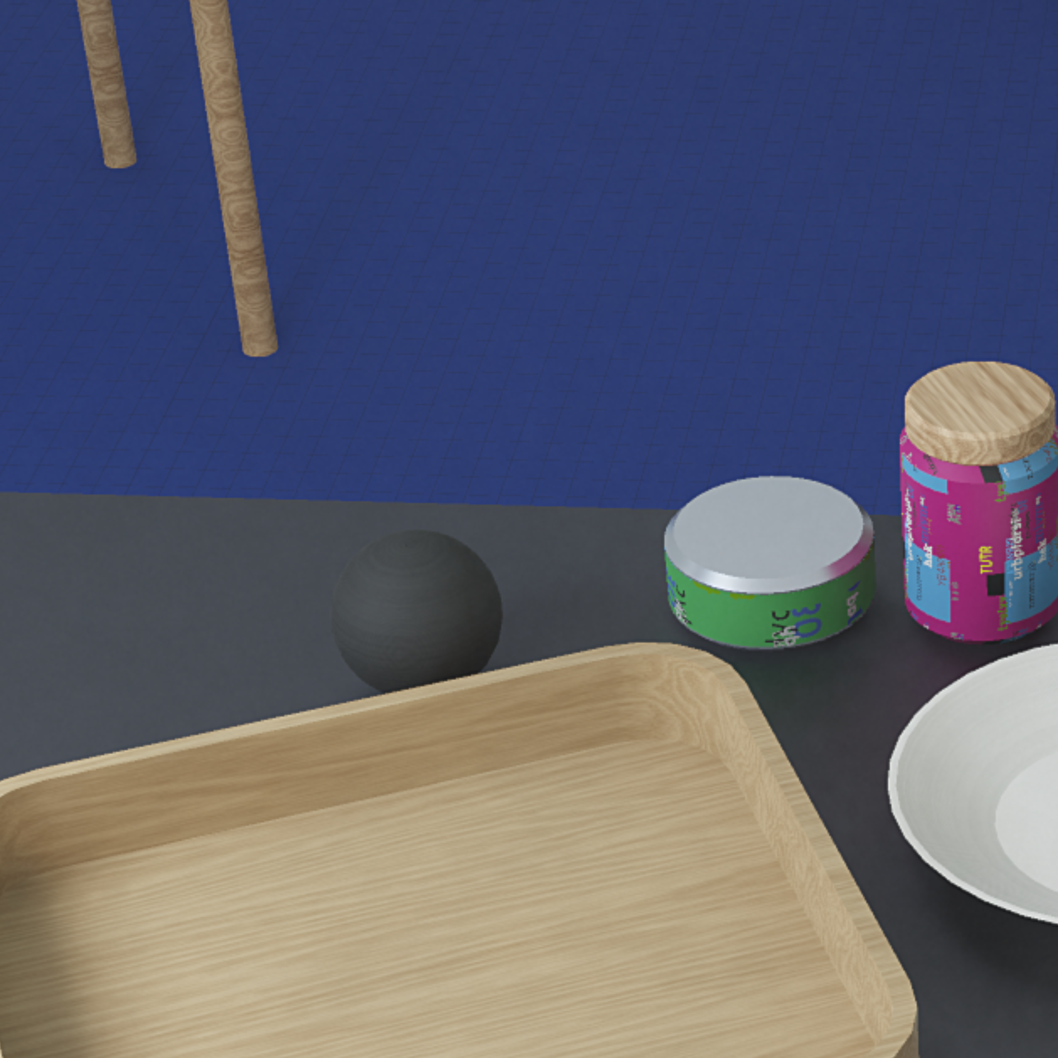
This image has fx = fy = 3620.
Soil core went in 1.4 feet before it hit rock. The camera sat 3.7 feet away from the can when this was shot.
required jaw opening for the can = 0.2 feet
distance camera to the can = 3.7 feet
